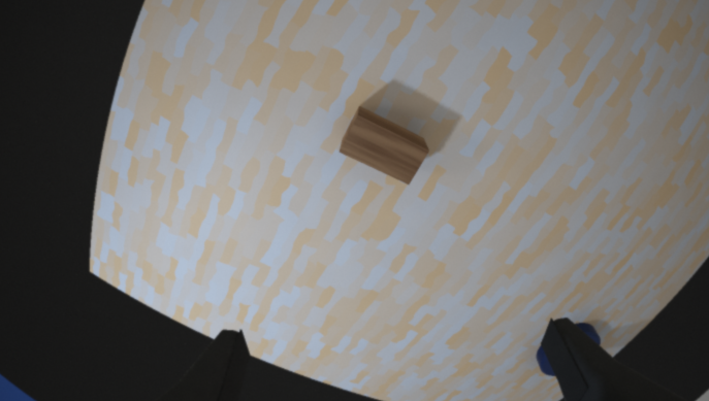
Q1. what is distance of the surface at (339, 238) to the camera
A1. 0.334 metres

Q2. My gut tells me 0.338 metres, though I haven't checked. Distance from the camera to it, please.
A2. 0.334 metres

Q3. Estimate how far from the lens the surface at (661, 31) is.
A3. 0.224 metres

